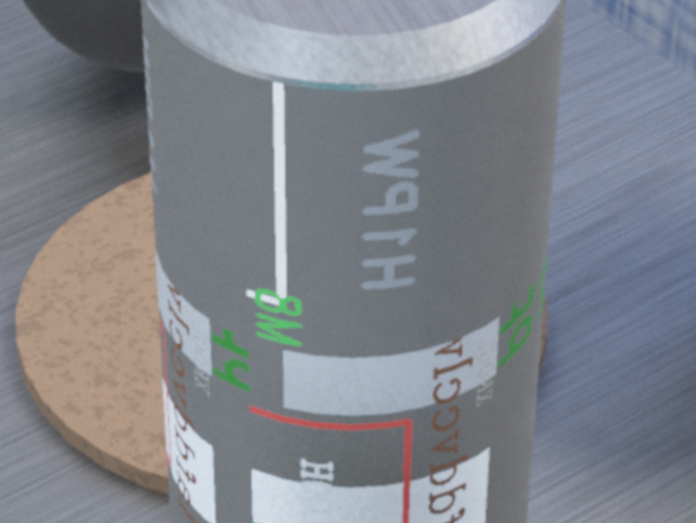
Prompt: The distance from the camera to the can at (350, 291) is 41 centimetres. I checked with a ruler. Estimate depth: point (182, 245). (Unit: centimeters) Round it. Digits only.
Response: 42

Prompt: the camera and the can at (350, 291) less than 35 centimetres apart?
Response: no

